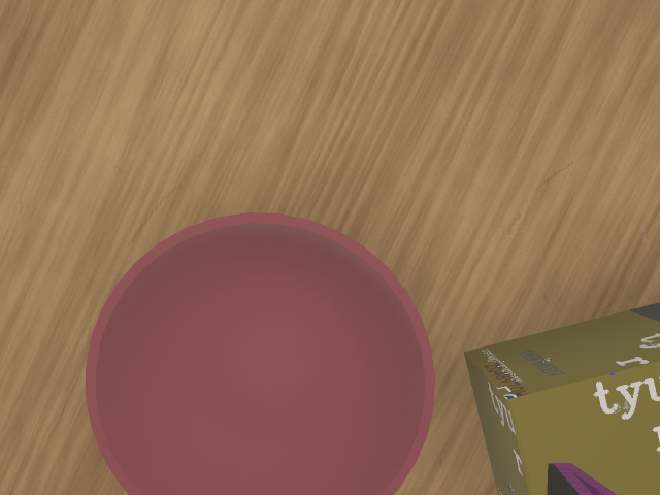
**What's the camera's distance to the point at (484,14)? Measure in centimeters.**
Approx. 18.7 centimetres.

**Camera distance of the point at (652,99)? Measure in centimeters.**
Approx. 18.9 centimetres.

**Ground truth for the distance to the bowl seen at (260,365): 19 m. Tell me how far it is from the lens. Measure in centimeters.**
About 19.2 centimetres, going by the photo. Is 19 m a typo?

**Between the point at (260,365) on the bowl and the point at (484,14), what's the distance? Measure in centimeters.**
Approx. 13.9 centimetres.

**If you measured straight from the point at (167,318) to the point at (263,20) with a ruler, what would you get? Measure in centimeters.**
Approx. 10.3 centimetres.

